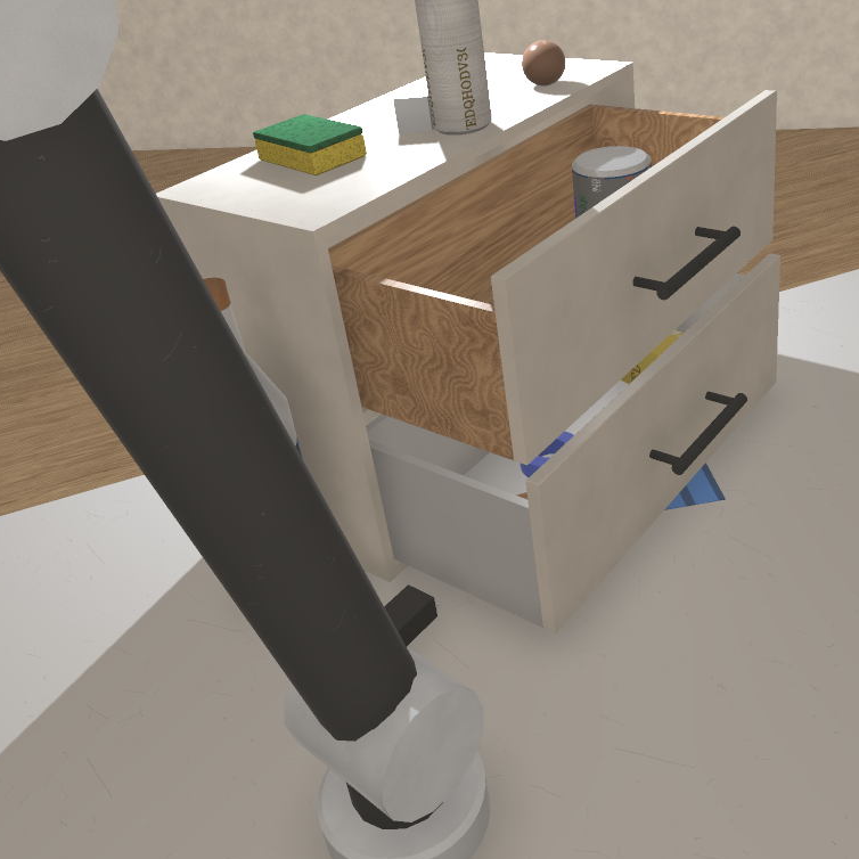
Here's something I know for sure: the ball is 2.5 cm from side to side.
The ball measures 2.5 cm across.
